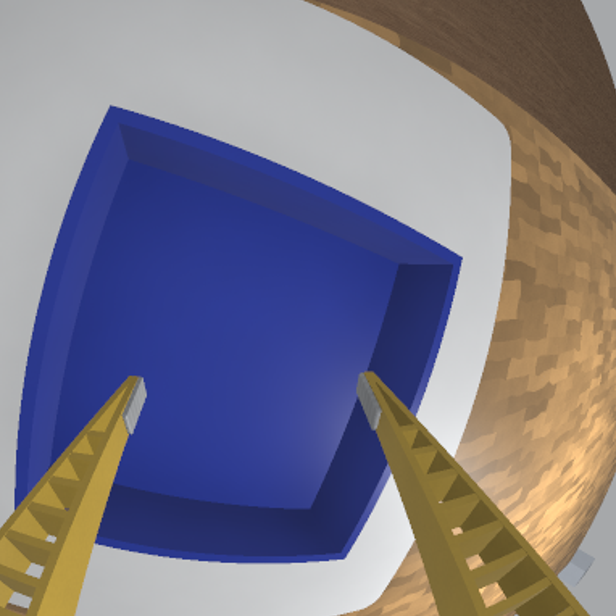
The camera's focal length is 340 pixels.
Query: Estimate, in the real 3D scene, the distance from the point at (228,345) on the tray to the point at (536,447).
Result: ~32.7 centimetres
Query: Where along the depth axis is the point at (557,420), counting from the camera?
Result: ~29.1 centimetres
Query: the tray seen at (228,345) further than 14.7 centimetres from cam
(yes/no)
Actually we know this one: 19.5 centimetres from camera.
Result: yes
